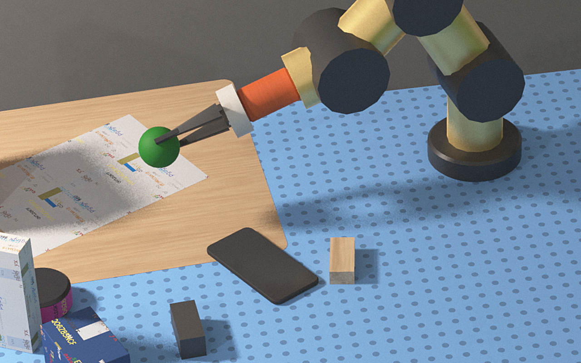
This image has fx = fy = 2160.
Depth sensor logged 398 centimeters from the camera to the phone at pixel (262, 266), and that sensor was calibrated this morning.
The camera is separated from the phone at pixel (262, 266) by 398 centimeters.
